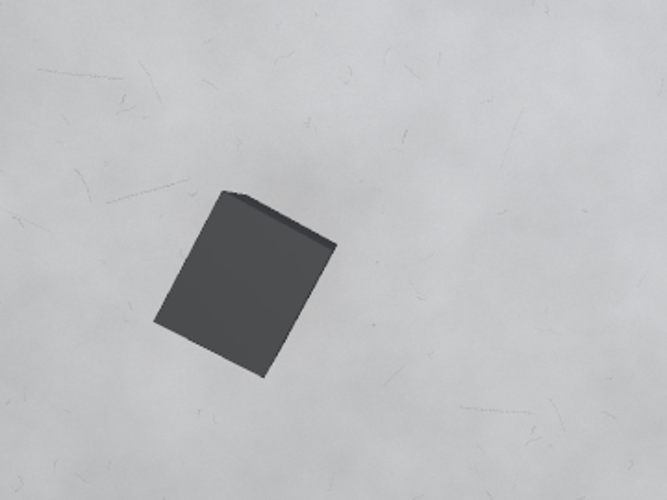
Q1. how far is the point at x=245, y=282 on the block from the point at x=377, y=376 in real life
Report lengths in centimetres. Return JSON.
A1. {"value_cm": 8}

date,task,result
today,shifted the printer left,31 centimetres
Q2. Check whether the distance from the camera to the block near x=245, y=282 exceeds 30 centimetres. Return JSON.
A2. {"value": false}

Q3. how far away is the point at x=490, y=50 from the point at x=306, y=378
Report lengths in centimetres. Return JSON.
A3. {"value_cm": 14}

